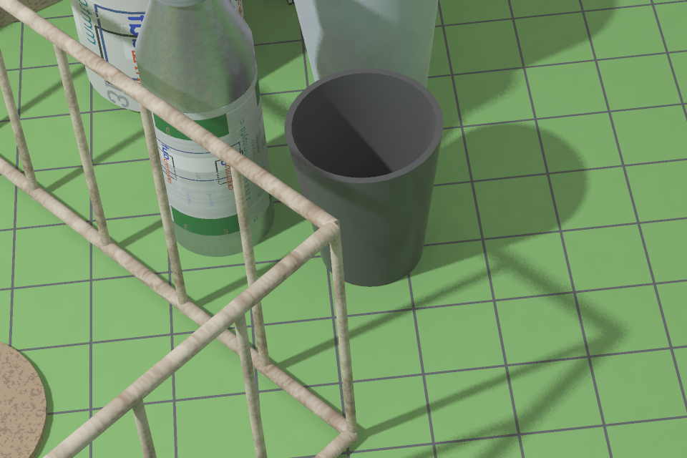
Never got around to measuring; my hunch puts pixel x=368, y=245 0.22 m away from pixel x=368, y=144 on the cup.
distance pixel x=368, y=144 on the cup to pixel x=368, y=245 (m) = 0.054
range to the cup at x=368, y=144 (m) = 0.803
